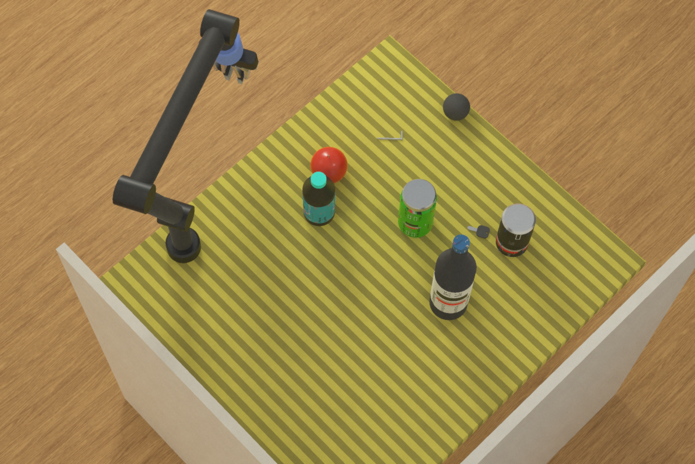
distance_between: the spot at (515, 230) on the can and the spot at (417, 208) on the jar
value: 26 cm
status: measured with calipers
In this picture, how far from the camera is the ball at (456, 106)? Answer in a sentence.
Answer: The depth of the ball at (456, 106) is 388 cm.
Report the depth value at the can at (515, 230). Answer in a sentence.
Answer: The distance between the lens and the can at (515, 230) is 363 cm.
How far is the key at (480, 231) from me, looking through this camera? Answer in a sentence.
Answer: The z-distance from the camera to the key at (480, 231) is 380 cm.
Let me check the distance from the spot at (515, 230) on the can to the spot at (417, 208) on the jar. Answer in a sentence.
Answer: The segment joining the spot at (515, 230) on the can and the spot at (417, 208) on the jar has a length of 26 cm.
